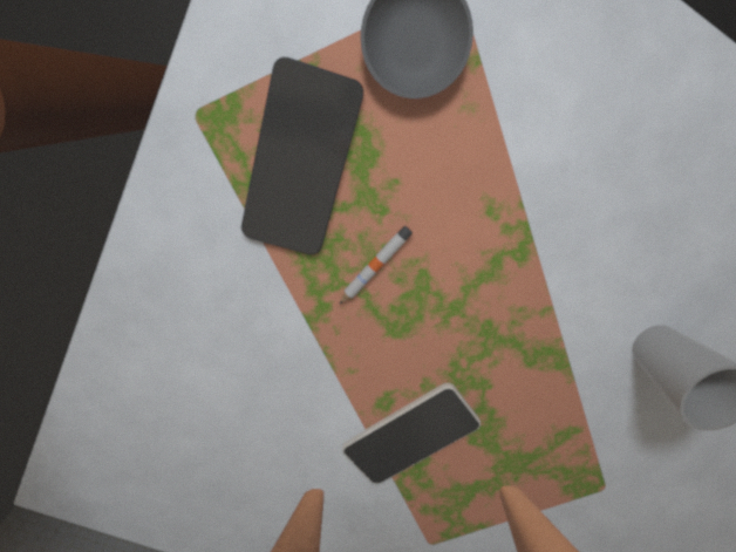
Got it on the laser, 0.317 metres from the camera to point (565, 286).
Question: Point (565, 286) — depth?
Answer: 0.317 metres

